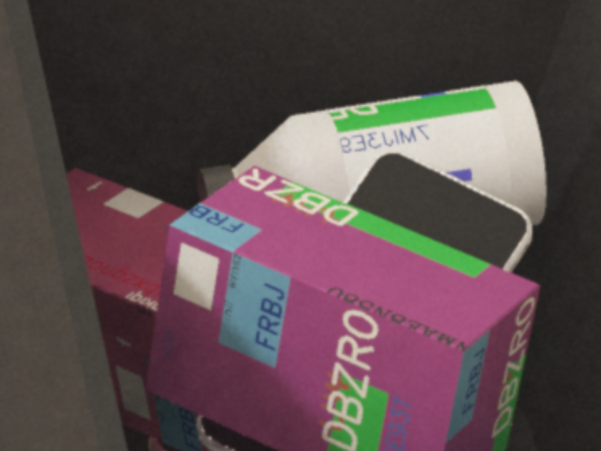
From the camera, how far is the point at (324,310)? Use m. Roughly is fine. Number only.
1.4
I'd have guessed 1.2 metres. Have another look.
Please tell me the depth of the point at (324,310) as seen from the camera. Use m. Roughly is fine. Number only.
1.4
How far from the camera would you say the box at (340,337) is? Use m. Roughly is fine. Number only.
1.4
